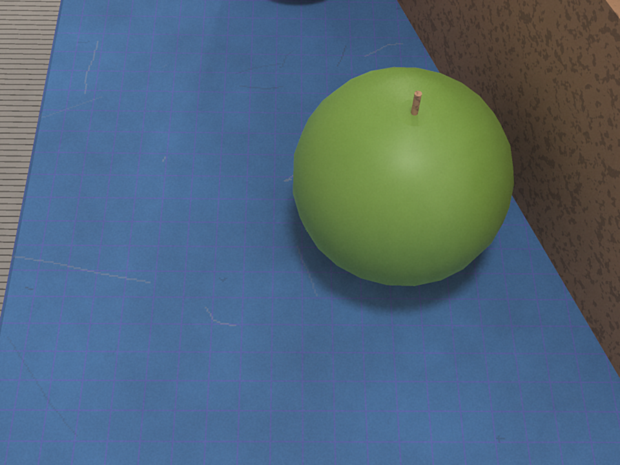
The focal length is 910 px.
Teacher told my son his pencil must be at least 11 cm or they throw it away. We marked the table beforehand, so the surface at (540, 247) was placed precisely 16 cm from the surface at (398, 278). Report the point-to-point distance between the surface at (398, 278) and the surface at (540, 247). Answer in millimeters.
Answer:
160 millimetres
